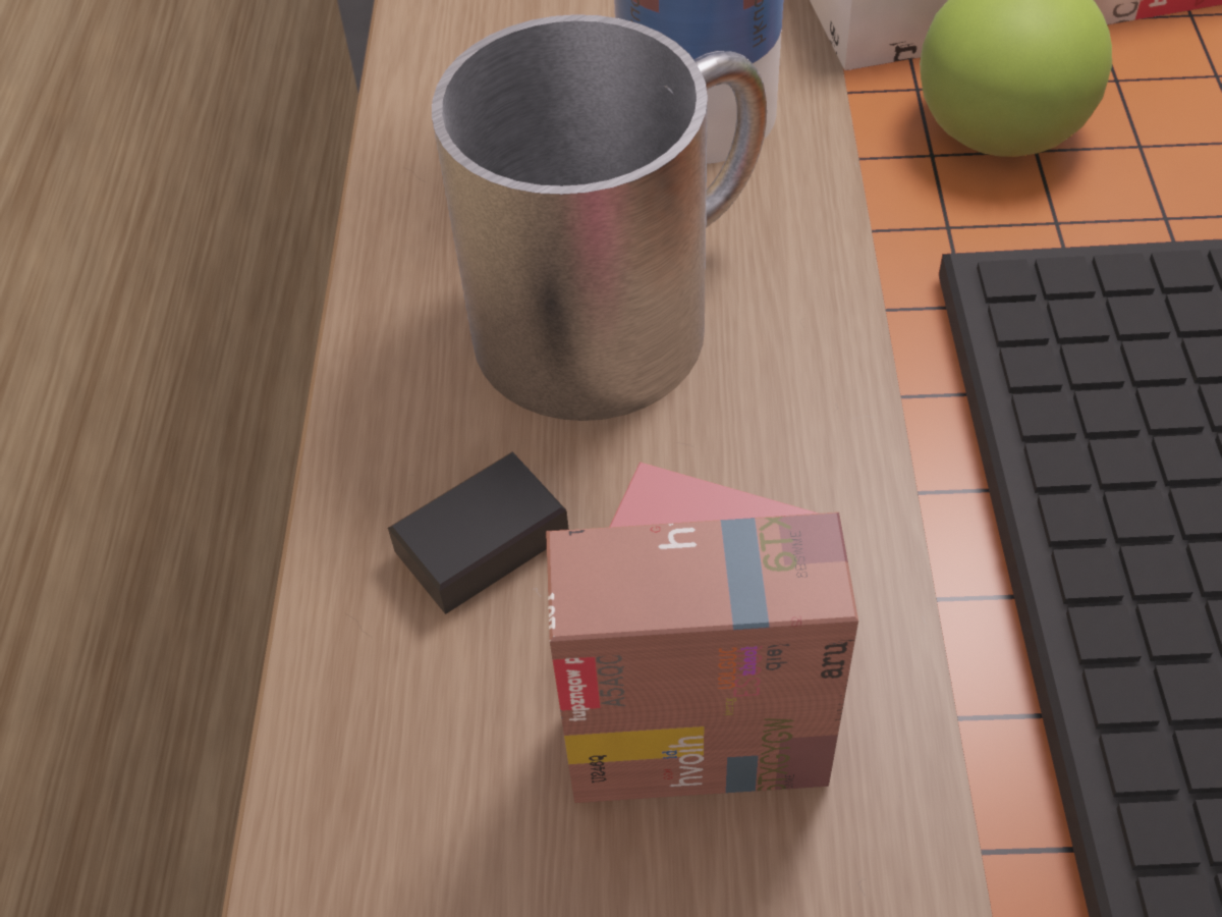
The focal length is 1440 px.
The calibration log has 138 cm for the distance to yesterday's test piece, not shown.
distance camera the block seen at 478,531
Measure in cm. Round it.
About 42 cm

